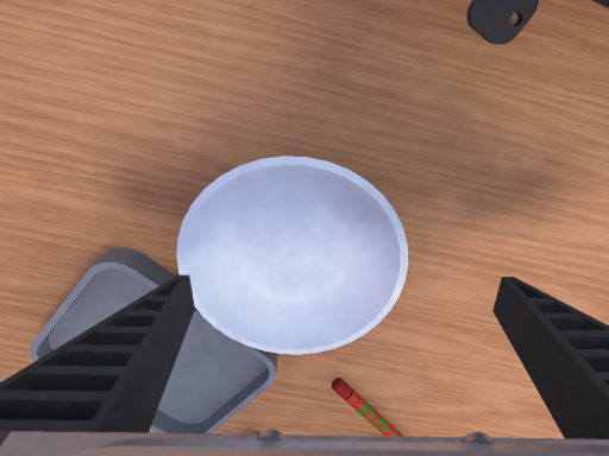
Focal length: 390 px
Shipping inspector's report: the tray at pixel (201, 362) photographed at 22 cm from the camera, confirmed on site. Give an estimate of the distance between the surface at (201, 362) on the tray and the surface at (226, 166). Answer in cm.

11.6 cm

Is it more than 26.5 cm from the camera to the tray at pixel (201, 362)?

nope

